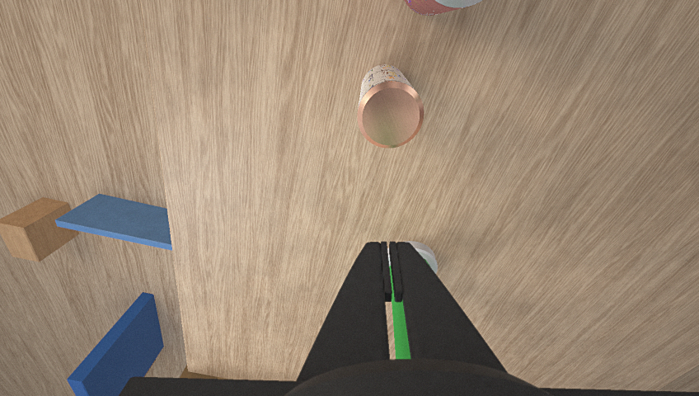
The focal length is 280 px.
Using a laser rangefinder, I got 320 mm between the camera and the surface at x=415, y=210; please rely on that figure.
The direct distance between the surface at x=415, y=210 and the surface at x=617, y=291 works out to 296 mm.
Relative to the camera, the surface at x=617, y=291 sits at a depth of 364 mm.
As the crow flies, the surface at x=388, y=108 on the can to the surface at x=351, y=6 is 120 mm.
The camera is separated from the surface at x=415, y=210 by 320 mm.
